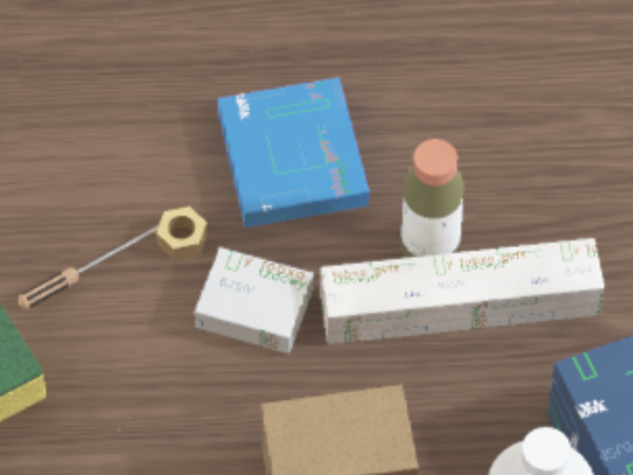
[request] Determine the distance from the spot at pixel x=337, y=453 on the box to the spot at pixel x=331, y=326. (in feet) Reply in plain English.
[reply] Straight line: 0.4 feet.
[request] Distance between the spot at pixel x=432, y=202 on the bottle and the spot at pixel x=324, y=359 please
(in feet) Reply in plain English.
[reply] Close to 0.5 feet.
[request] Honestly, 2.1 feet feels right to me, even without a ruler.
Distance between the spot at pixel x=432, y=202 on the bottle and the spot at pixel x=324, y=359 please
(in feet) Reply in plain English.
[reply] My estimate is 0.5 feet.
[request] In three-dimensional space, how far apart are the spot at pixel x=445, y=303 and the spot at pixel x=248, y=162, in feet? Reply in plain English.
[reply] It's about 0.6 feet.
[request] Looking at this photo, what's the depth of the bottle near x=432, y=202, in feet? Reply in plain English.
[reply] 7.1 feet, roughly.
